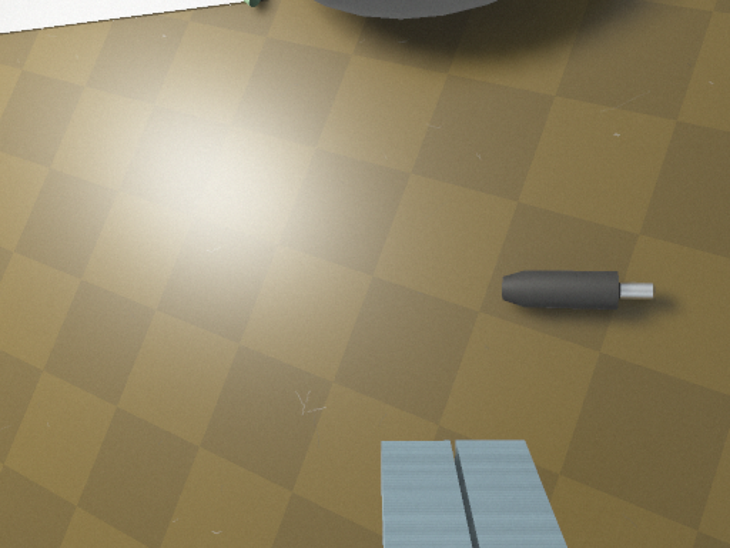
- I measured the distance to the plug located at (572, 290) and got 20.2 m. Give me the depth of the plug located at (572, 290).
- Roughly 20.2 centimetres. The 20.2 m figure must have the wrong number or unit.
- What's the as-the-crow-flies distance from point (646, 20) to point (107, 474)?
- ~26.2 centimetres
